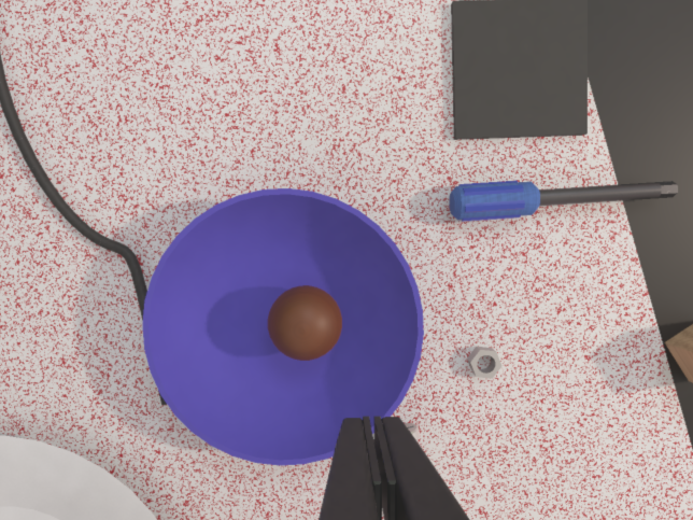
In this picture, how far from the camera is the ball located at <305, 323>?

24.3cm

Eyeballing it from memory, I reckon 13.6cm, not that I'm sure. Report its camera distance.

24.3cm

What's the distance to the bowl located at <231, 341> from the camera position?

28.2cm

